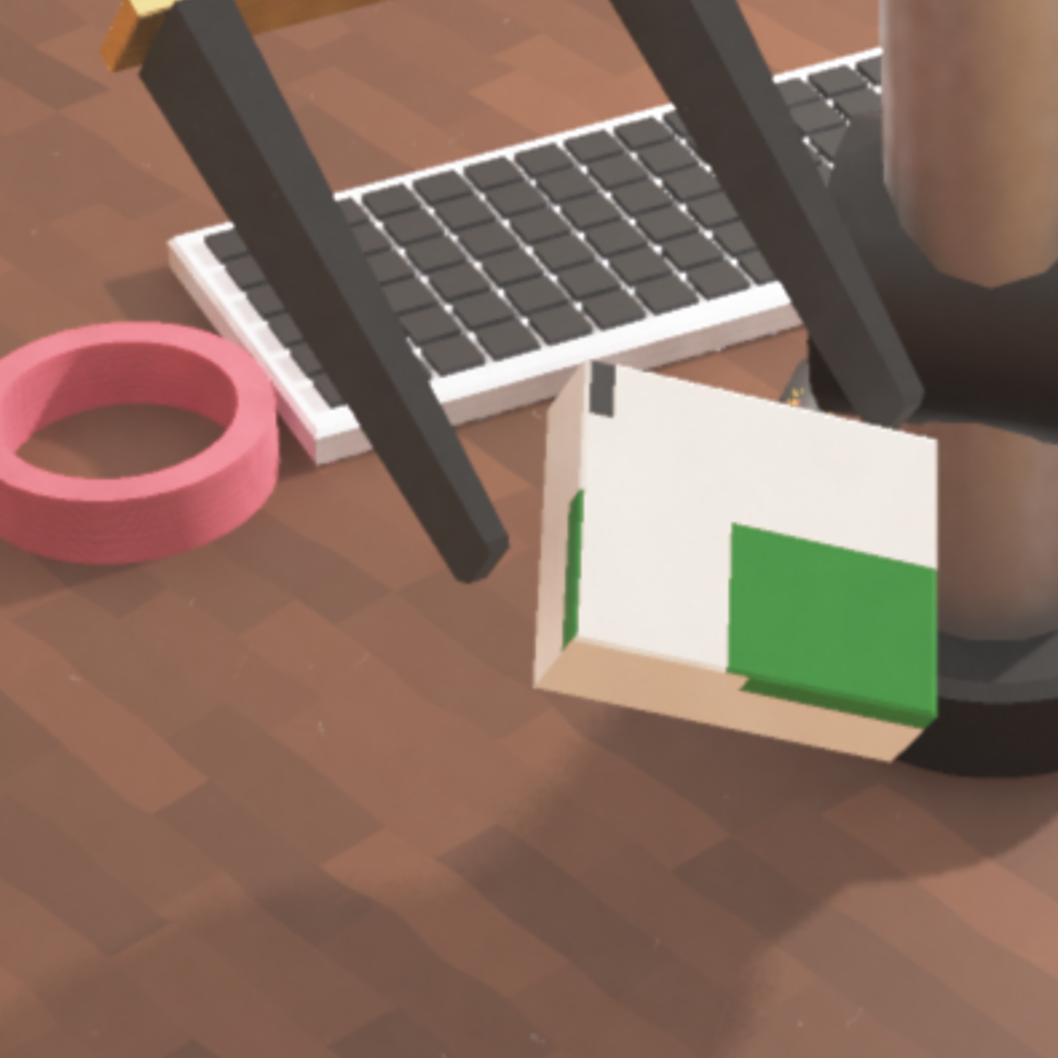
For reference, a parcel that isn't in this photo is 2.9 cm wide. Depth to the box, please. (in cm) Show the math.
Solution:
Actual size ~ 7.7 cm
Endpoints: (546, 519), (934, 601)
Size in the image = sqrt((934 - 546)**2 + (601 - 519)**2) = 397 px
Focal length ~ 4190 px
Distance from the camera = focal length * actual size / size in the image = 4190 * 7.7 / 397 = 81.3 cm
